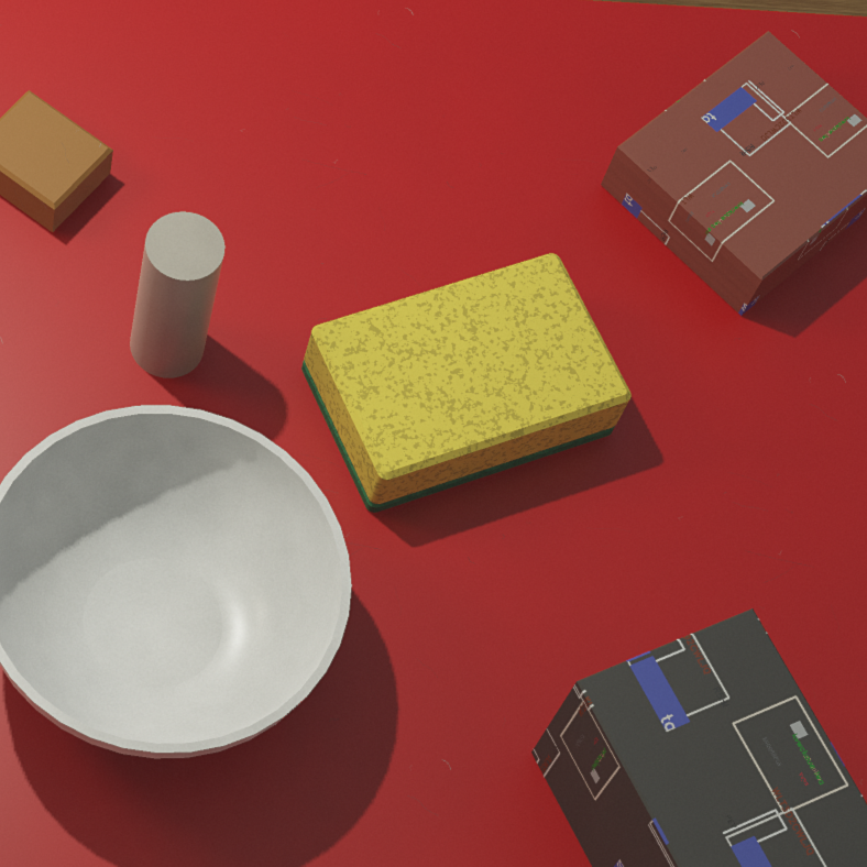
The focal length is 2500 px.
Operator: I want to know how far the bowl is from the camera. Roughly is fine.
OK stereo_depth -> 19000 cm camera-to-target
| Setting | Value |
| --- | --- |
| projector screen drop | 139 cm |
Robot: 19000 cm can't be right. It looks like about 85 cm.
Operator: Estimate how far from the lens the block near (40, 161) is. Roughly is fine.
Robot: About 91 cm
